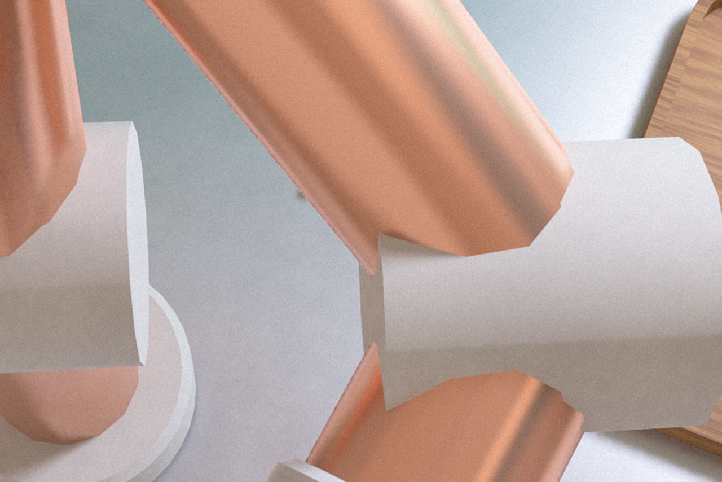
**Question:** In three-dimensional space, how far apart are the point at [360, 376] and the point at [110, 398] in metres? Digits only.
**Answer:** 0.209

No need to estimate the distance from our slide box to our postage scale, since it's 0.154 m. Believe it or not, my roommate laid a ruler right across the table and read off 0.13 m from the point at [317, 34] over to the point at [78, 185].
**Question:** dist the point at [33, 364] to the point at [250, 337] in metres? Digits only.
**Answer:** 0.198

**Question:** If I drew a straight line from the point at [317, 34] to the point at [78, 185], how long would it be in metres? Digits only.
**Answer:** 0.13

